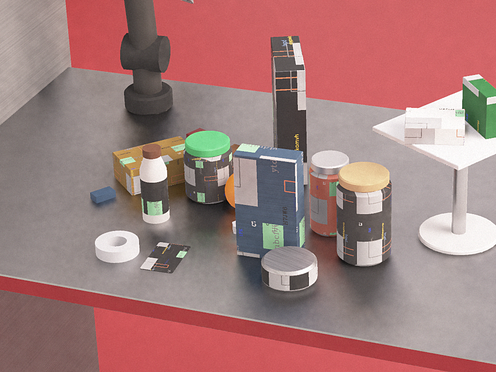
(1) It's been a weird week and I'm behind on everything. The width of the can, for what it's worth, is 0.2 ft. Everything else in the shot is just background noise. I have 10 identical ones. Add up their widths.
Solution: 2 ft
